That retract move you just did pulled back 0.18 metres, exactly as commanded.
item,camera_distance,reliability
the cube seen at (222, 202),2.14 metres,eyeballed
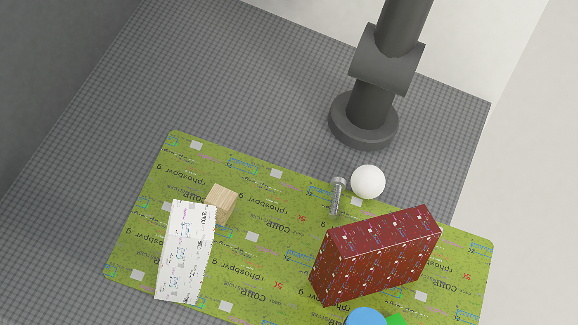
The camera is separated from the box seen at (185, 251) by 1.95 metres.
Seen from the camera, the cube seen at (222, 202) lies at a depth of 2.17 metres.
